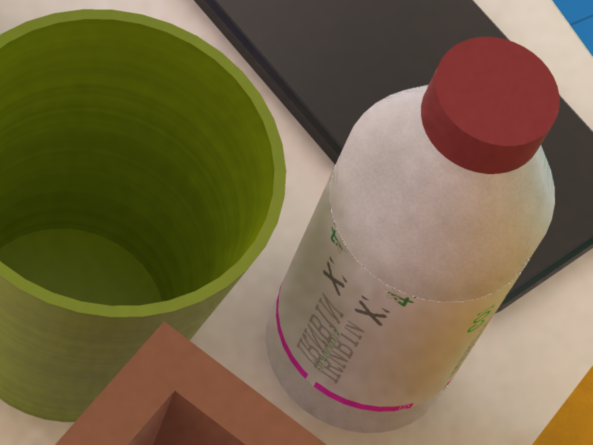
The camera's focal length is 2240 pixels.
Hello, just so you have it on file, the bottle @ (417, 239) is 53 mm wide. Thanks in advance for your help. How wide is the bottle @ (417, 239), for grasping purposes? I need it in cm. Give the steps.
Physical span: about 5.3 cm (as stated)
No estimate is needed, so the answer is 5.3 cm.
